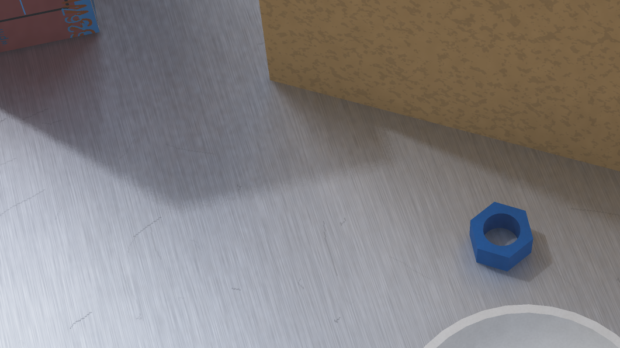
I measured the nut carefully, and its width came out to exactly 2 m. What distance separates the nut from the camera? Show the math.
2 m can't be right, so I'll go by the picture.
Physical span ~ 2.2 cm
Endpoints: (469, 227), (532, 245)
Apparent span = sqrt((532 - 469)**2 + (245 - 227)**2) = 66 px
Focal length ~ 1530 px
Distance = focal length * physical span / apparent span = 1530 * 2.2 / 66 = 51.0 cm
